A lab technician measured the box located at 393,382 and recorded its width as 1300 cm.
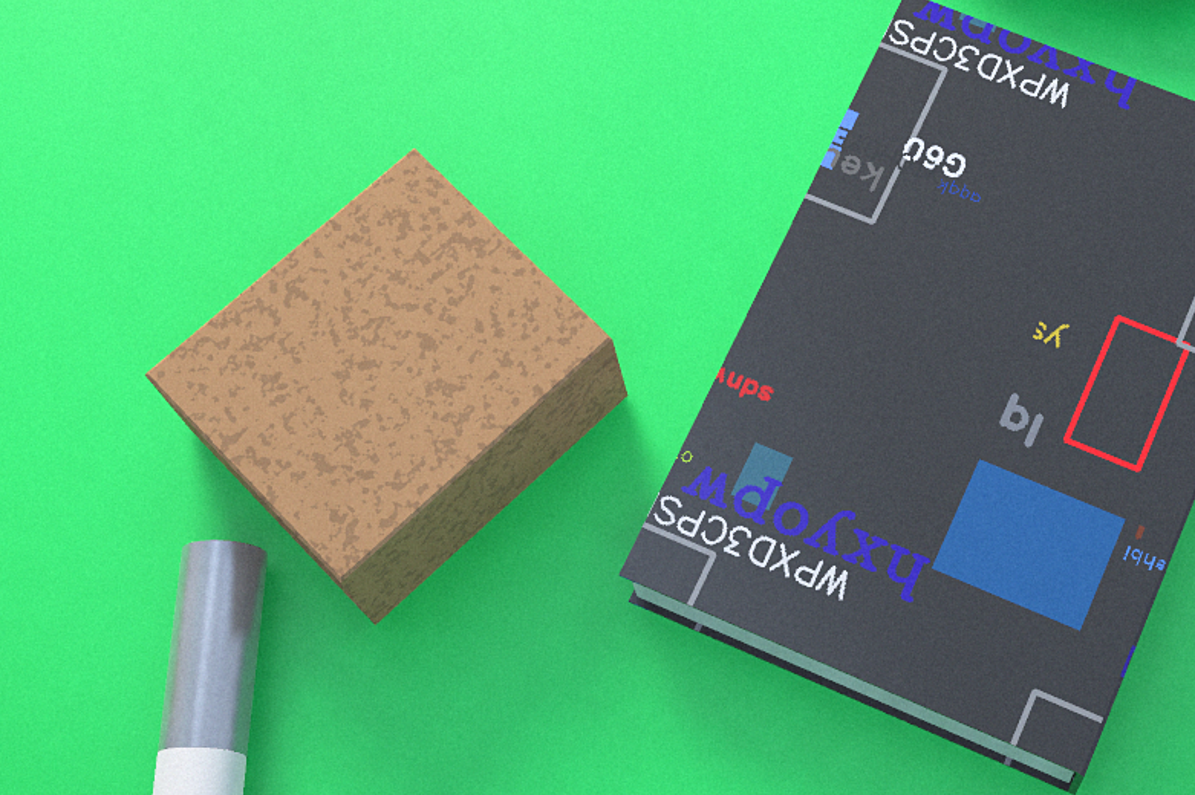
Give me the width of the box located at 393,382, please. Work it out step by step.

1300 cm can't be right, so I'll go by the picture.
Depth ≈ 55.1 cm
Edge pixels: (259, 500), (526, 257)
Apparent span = √((526 − 259)² + (500 − 257)²) = 361 px
Focal length ≈ 2250 px
True span = depth × apparent span ÷ focal length = 55.1 × 361 ÷ 2250 = 8.8 cm
